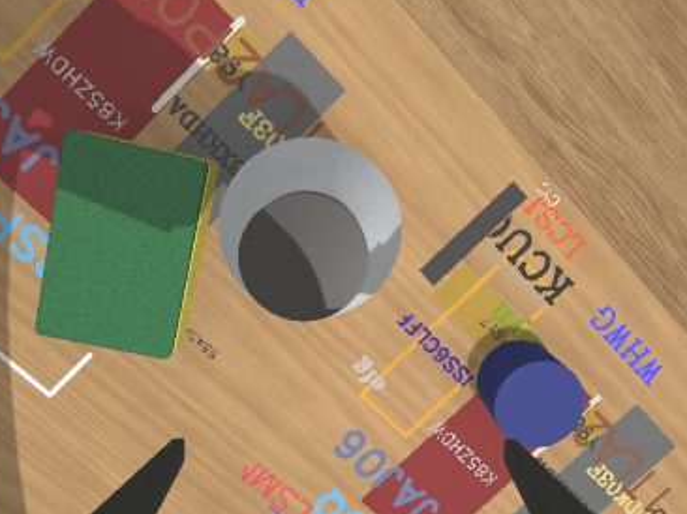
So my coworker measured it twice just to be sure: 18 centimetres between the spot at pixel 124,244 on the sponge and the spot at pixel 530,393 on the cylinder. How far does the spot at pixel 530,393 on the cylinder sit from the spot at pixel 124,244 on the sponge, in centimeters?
18 centimetres
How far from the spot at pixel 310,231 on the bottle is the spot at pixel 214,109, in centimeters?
approx. 14.6 centimetres
